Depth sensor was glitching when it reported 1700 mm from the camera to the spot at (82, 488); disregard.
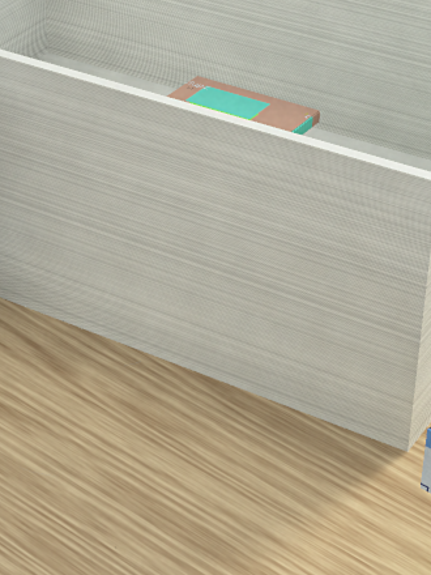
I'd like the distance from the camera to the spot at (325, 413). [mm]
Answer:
1148
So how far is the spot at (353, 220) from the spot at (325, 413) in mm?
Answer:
167
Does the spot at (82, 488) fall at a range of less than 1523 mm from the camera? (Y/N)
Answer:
Y.
